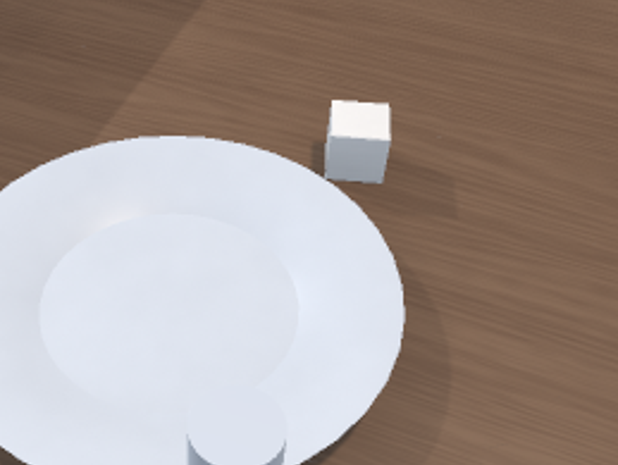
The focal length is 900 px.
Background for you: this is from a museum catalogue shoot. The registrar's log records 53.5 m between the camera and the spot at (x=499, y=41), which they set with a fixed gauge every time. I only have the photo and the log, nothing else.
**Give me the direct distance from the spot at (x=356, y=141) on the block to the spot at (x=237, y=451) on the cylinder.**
About 21.5 cm

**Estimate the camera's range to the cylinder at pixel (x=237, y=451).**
About 23.5 cm

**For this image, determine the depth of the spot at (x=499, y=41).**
That 53.5 m doesn't fit this picture. I'd estimate 53.5 cm.

